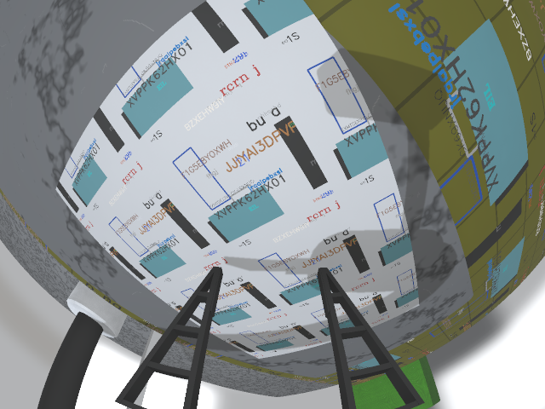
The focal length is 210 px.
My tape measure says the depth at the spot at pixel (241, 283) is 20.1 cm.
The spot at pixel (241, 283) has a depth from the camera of 20.1 cm.
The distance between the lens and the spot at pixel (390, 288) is 21 cm.
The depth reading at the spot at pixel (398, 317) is 25.1 cm.
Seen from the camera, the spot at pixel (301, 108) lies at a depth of 12.1 cm.
